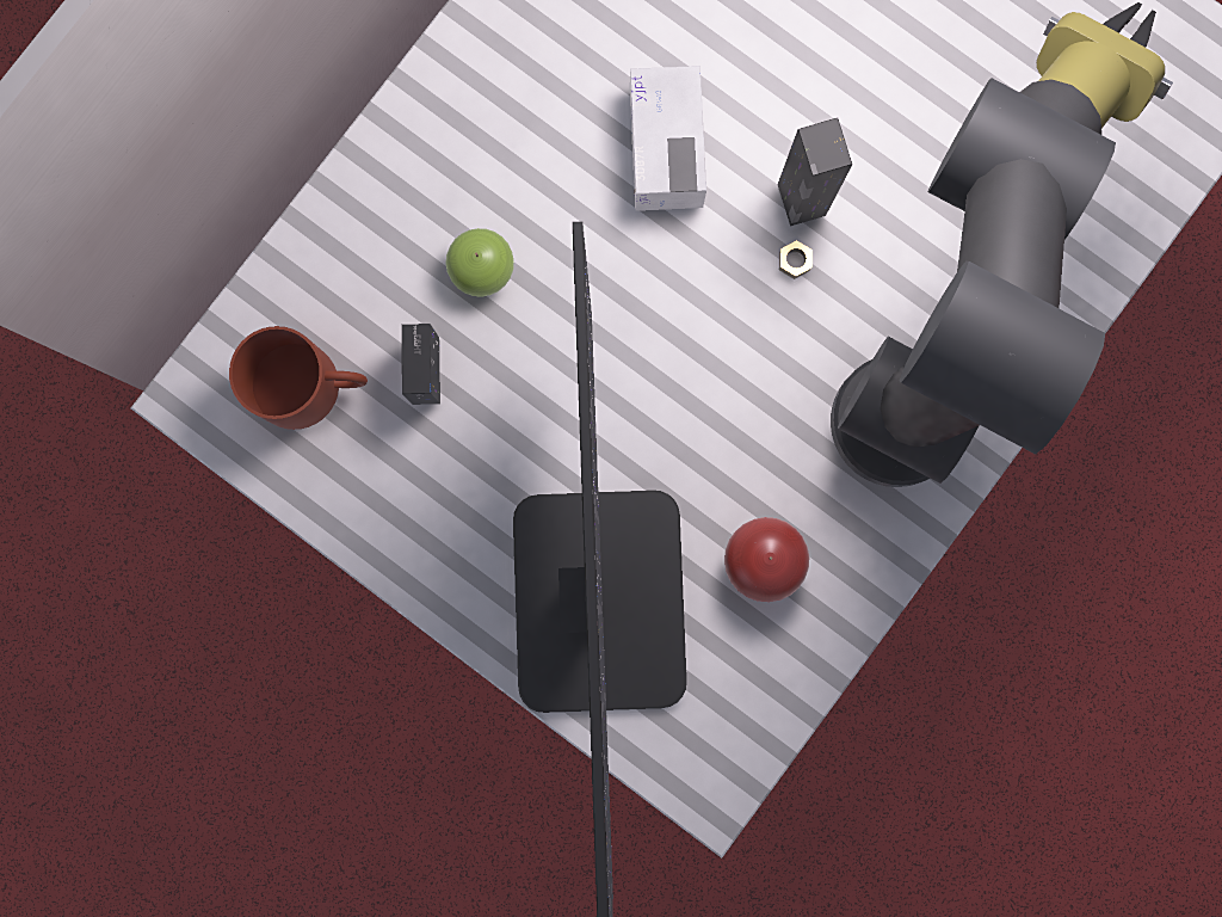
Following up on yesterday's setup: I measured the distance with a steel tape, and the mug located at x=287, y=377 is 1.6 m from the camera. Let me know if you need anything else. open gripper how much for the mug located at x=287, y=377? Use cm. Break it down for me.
Depth ≈ 160.0 cm (as stated)
Endpoints: (237, 346), (329, 408)
Apparent size = √((329 − 237)² + (408 − 346)²) = 111 px
Focal length ≈ 1660 px
Real size = depth × apparent size / focal length = 160.0 × 111 / 1660 = 10.7 cm
